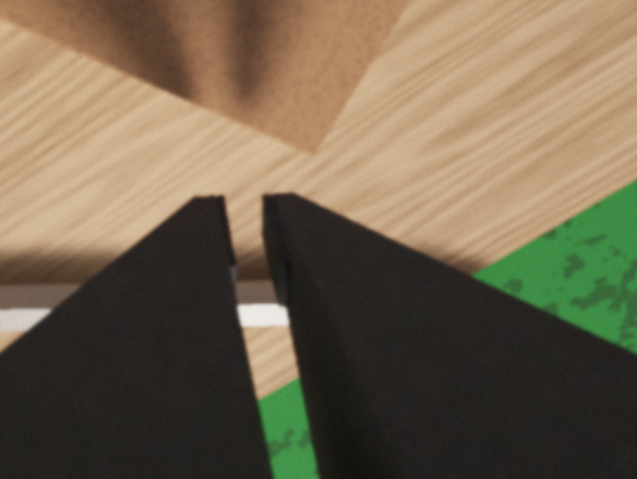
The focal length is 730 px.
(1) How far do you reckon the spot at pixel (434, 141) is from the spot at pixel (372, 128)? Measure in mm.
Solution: 14
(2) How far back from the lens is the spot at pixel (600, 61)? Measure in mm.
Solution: 161
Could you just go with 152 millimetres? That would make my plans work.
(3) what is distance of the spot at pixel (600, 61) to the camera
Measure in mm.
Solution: 161
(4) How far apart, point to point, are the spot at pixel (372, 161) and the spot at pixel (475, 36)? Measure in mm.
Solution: 33
